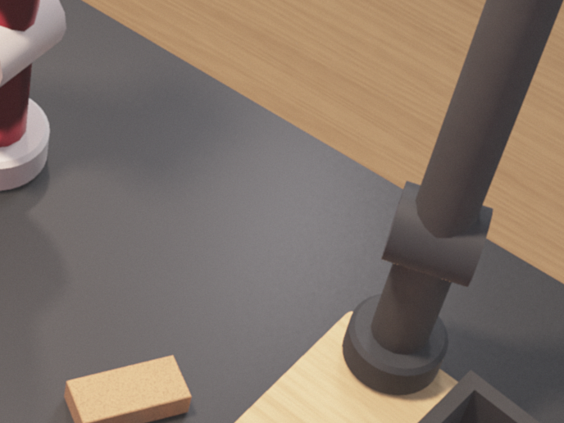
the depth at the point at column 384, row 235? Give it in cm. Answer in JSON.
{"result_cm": 145}
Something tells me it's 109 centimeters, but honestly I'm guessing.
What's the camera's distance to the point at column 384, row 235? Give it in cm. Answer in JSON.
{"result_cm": 145}
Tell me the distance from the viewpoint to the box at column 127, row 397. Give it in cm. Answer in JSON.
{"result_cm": 127}
